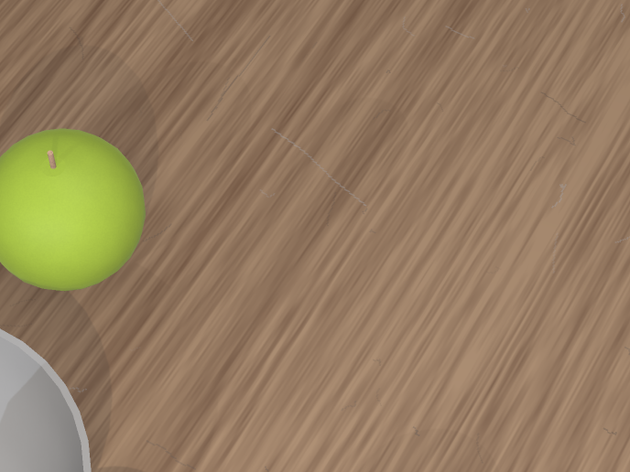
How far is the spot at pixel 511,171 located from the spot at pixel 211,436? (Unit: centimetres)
Approximately 20 centimeters.

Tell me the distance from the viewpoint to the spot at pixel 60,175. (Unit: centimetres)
Approximately 67.3 centimeters.

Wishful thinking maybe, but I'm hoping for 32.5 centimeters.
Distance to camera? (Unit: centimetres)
Approximately 67.3 centimeters.

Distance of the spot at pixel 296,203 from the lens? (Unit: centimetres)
Approximately 74.7 centimeters.

